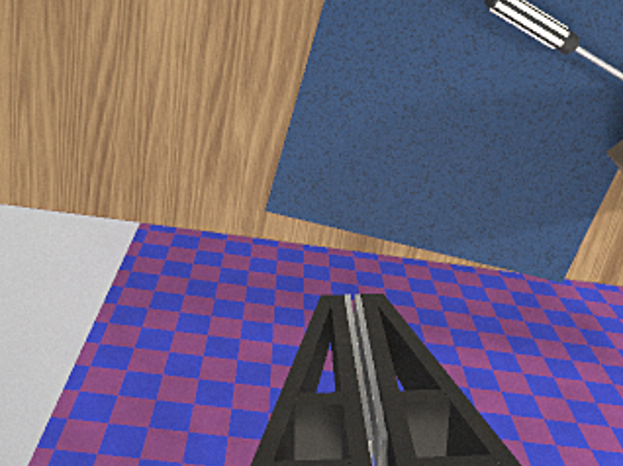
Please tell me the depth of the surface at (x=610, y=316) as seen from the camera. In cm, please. 113.9 cm
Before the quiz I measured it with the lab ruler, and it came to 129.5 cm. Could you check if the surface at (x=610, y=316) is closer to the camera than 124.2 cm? no
